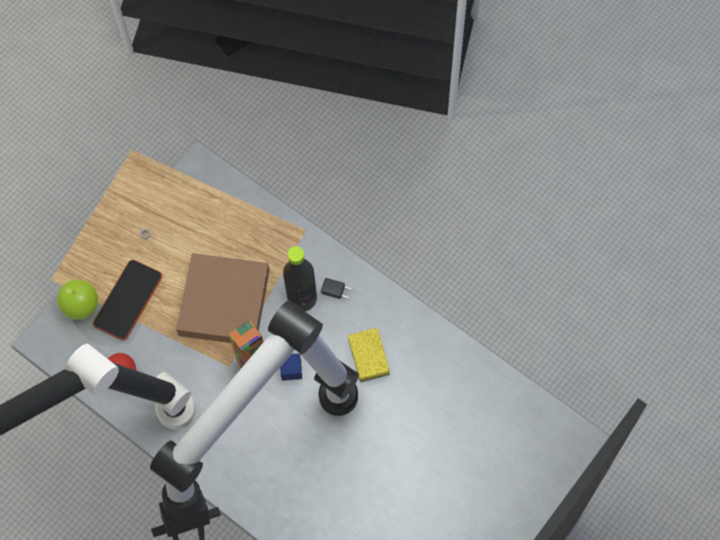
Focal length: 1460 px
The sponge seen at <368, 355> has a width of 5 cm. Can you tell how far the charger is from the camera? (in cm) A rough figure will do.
243 cm from the camera.
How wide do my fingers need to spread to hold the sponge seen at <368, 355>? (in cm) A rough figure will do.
5 cm
